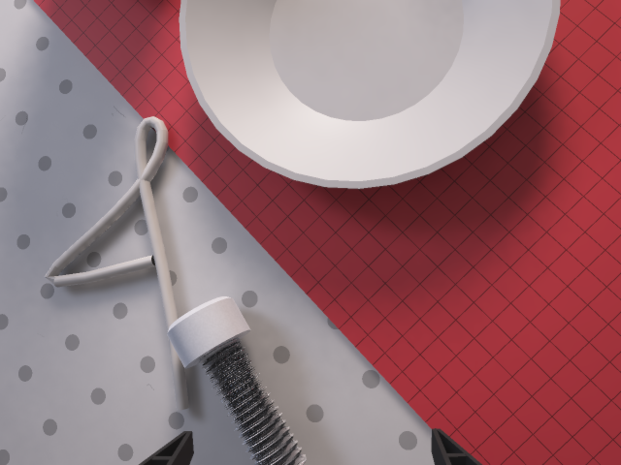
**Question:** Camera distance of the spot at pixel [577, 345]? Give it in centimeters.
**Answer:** The range from the camera to the spot at pixel [577, 345] is 19 centimetres.

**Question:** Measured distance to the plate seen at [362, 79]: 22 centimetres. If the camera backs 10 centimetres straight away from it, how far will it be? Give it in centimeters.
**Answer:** Going by the figure you gave, it's 32 centimetres.

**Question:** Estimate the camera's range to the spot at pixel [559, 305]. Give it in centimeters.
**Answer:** The spot at pixel [559, 305] has a depth from the camera of 19 centimetres.

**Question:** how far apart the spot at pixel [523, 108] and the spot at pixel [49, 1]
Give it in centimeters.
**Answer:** From the spot at pixel [523, 108] to the spot at pixel [49, 1] it is 25 centimetres.

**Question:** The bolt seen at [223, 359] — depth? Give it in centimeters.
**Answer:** The camera sees the bolt seen at [223, 359] at a depth of 20 centimetres.

